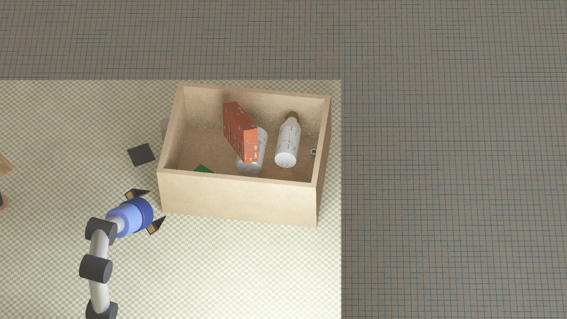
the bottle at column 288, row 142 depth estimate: 3.8 m
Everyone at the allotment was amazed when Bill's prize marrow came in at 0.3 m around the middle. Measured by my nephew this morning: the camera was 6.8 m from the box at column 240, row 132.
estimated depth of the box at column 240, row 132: 6.8 m
